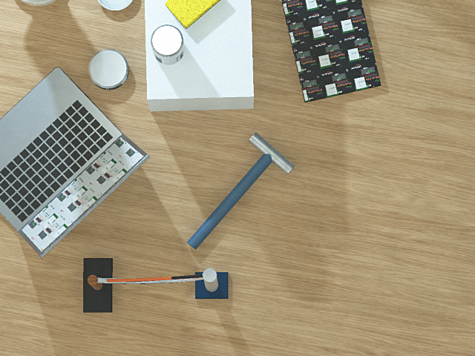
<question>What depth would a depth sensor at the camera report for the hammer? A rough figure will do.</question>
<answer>5.5 metres</answer>
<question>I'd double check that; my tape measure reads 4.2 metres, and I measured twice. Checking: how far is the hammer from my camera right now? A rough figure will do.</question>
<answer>4.2 metres</answer>
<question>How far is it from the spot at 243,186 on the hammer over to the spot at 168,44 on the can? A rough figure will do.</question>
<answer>0.3 metres</answer>
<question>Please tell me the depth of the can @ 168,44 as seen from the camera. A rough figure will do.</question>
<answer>4 metres</answer>
